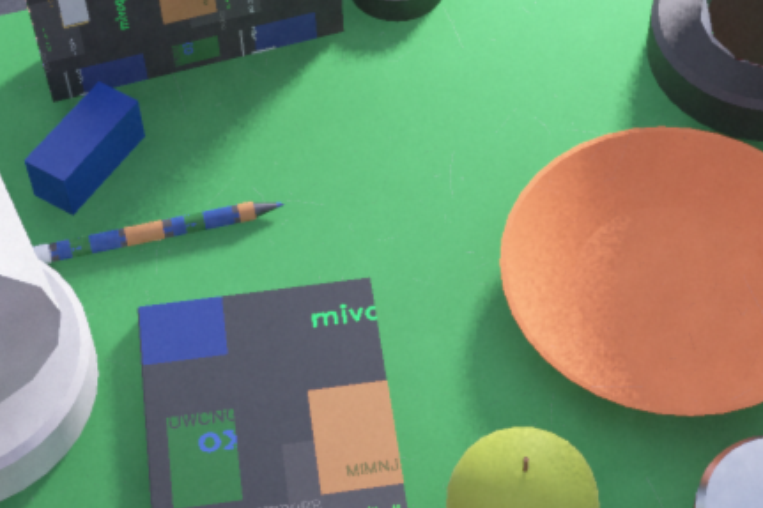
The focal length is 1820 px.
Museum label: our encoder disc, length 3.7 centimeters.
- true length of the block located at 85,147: 7.3 centimeters.
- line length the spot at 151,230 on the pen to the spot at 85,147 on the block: 5.8 centimeters.
